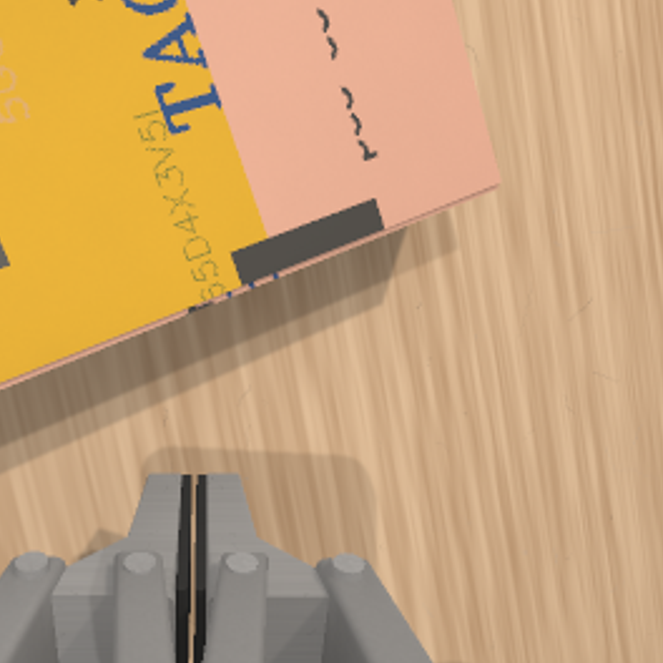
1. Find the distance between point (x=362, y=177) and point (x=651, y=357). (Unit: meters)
0.124
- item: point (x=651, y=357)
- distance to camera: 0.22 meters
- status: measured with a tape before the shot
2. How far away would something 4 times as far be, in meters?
0.88
